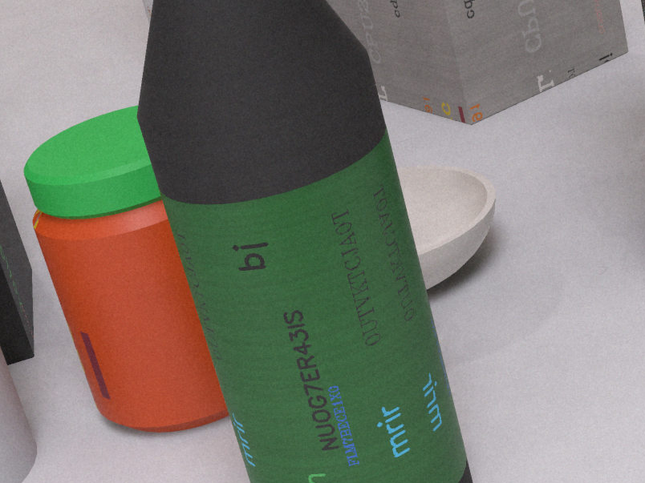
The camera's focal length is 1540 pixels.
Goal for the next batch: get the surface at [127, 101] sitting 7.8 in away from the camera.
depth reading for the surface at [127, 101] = 34.9 in
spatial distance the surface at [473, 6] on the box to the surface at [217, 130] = 14 in
